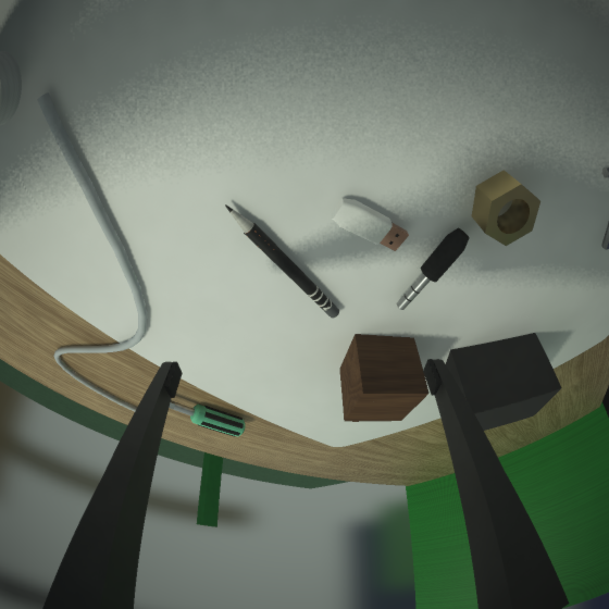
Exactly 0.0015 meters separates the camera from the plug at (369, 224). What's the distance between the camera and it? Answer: Roughly 0.136 meters. The 0.0015 meters figure must have the wrong number or unit.
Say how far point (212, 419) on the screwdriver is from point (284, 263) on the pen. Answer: Roughly 0.217 meters.
